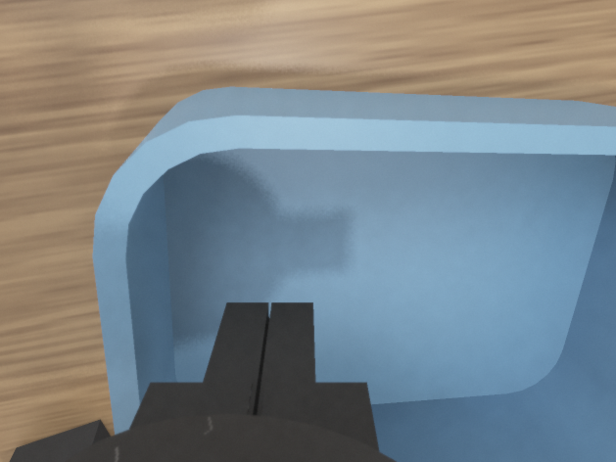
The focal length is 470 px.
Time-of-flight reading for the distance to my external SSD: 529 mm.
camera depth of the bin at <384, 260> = 204 mm
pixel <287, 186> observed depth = 184 mm
